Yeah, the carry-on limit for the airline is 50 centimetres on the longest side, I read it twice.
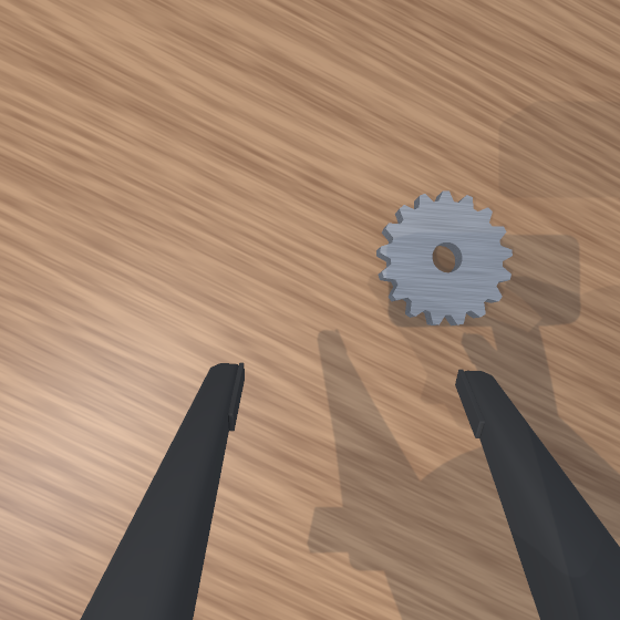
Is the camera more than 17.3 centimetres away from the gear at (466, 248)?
Yes.
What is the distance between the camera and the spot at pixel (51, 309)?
Roughly 19.6 centimetres.
